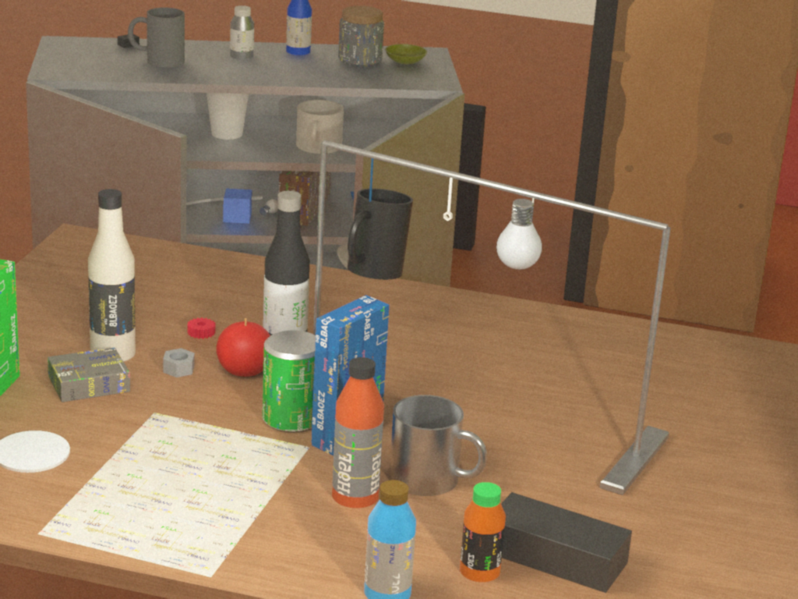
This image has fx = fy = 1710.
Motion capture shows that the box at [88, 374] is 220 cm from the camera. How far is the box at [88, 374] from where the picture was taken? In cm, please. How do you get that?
Depth ≈ 220.0 cm (from the question)
There's nothing to calculate: the depth is 220.0 cm.
